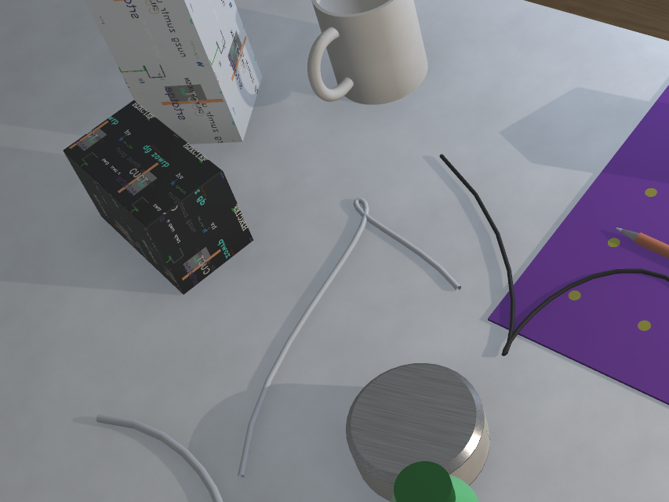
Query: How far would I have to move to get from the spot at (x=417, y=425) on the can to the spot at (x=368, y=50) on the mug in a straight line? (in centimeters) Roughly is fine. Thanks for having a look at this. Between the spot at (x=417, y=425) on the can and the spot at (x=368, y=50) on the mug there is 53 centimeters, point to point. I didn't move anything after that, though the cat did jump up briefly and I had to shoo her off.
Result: 53 centimeters
